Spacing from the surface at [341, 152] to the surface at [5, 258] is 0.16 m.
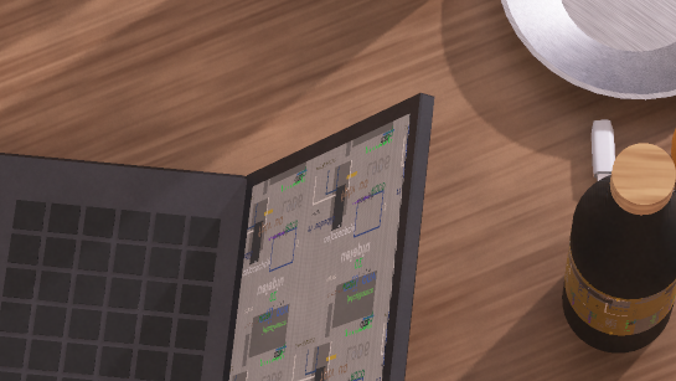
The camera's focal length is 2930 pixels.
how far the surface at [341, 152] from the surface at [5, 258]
0.16 m
